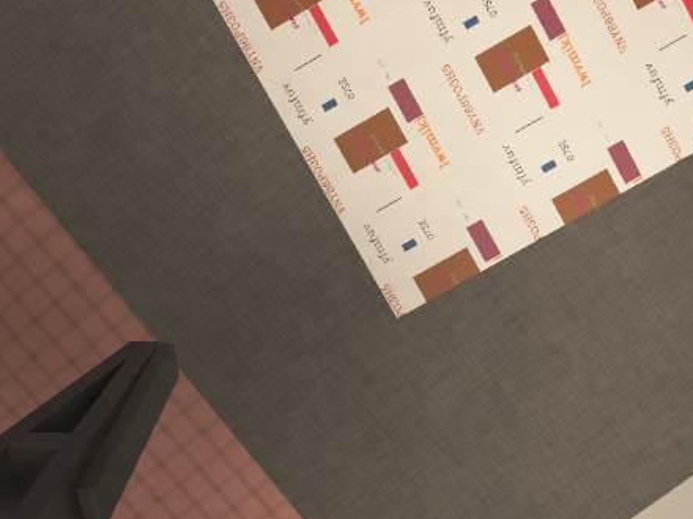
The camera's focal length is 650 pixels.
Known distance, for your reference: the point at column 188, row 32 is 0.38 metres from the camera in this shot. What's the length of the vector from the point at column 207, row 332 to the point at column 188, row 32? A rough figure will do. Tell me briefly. I get 0.17 metres.
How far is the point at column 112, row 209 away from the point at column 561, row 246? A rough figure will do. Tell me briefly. It comes to 0.26 metres.
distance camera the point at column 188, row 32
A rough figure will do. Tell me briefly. I'll go with the given 0.38 metres.
